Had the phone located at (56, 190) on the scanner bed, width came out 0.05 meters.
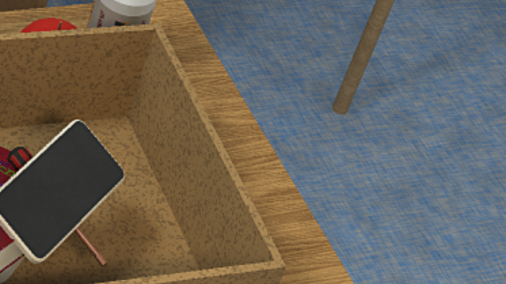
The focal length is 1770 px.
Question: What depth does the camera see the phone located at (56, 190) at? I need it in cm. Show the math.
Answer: Actual size = 5.0 cm, as given
Endpoints: (28, 161), (84, 221)
Size in the image = sqrt((84 - 28)**2 + (221 - 161)**2) = 82 px
Distance from the camera = focal length * actual size / size in the image = 1770 * 5.0 / 82 = 107.9 cm
